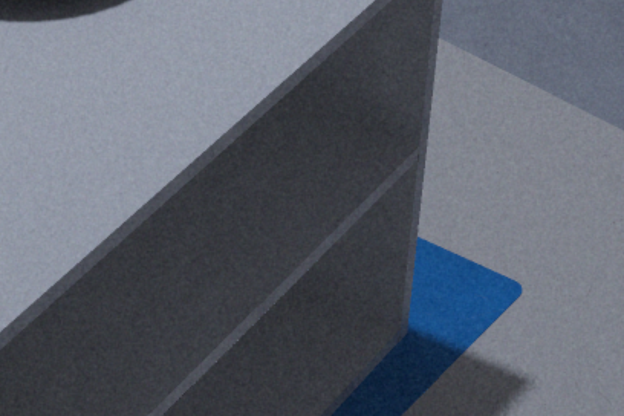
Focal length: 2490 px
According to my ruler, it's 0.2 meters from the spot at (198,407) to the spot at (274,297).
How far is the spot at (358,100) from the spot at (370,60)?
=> 0.04 meters
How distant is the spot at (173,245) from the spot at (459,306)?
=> 0.36 meters
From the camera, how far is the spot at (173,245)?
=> 1.82 meters
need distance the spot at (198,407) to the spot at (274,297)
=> 0.2 meters
